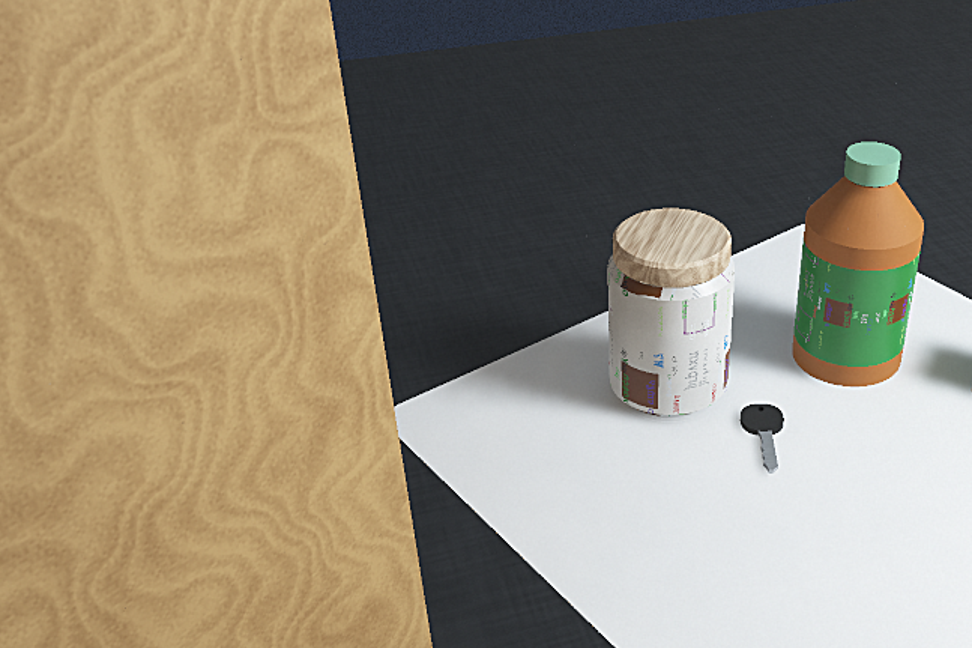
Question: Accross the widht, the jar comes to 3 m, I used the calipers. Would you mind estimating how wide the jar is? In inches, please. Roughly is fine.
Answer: It looks closer to 3 inches, so I'd double-check that 3 m.

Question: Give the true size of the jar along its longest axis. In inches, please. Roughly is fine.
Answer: about 5 inches

